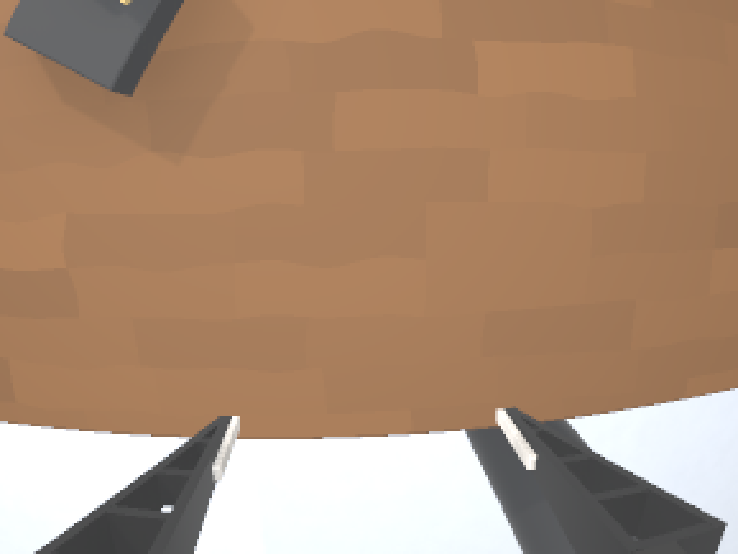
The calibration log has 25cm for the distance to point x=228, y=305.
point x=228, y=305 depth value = 25cm
